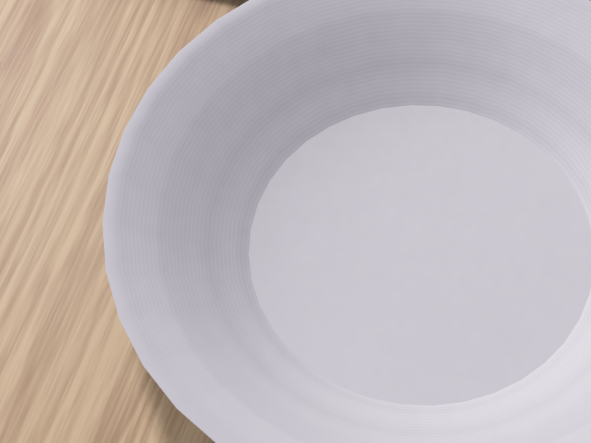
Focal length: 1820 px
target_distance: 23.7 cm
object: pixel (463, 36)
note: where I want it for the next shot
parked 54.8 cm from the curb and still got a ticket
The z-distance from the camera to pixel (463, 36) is 43 cm.
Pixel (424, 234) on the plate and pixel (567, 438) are 6.3 cm apart.
